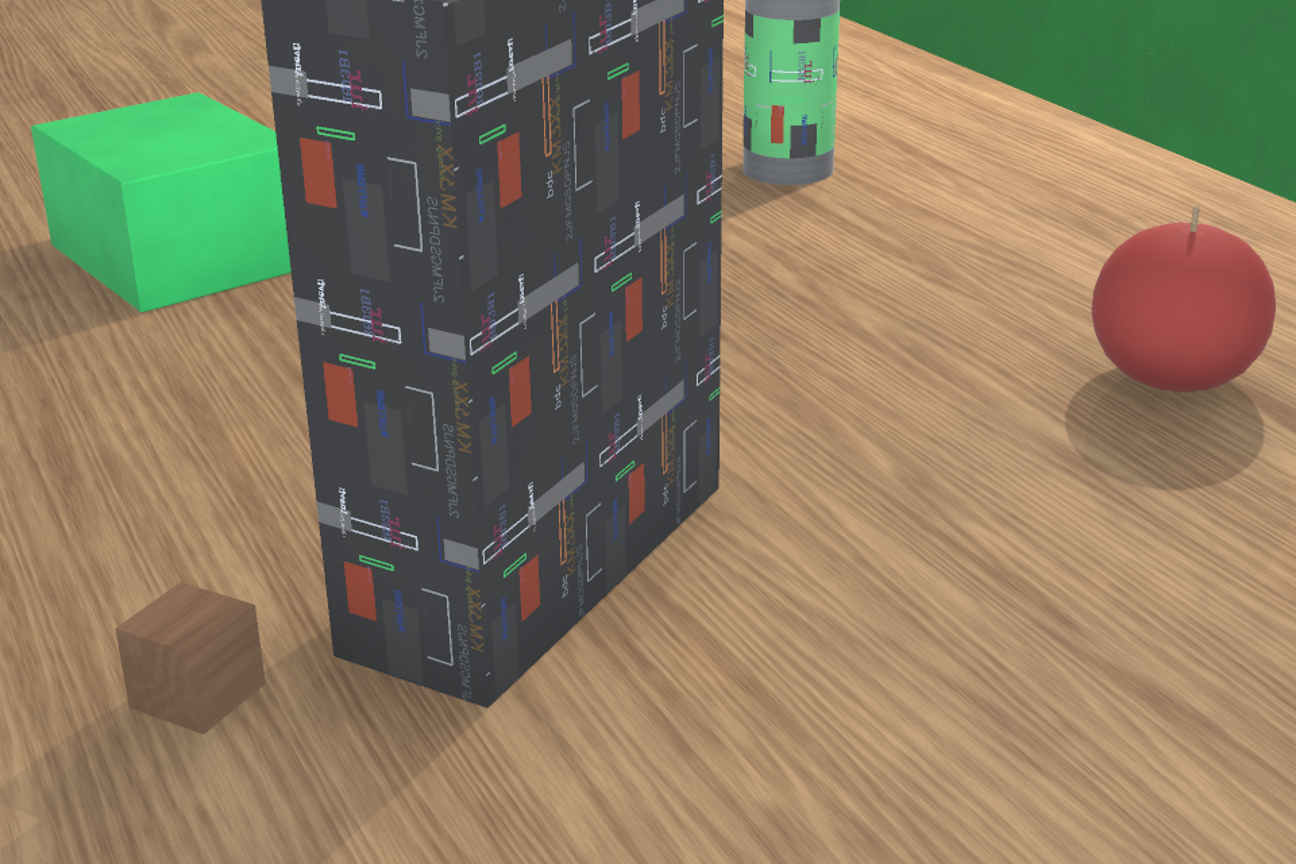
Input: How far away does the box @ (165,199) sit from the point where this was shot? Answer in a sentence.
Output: Along the camera's viewing axis, the box @ (165,199) is 795 millimeters out.
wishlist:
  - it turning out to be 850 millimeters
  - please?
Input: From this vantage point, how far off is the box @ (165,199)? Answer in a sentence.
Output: The distance from the camera to the box @ (165,199) is 795 millimeters.
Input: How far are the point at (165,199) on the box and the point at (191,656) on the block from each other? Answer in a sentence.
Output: The distance from the point at (165,199) on the box to the point at (191,656) on the block is 338 millimeters.
